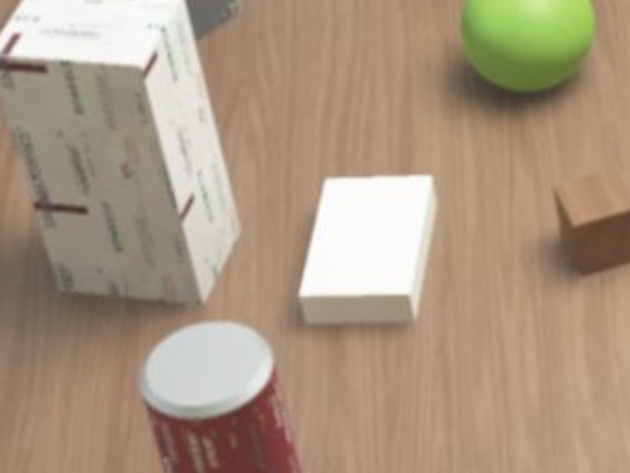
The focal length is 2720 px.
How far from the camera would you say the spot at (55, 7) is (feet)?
roughly 4.9 ft
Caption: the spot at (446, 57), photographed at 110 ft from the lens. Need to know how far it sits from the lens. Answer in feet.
About 5.5 ft, going by the photo. Is 110 ft a typo?
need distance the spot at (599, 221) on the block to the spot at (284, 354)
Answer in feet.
roughly 0.6 ft
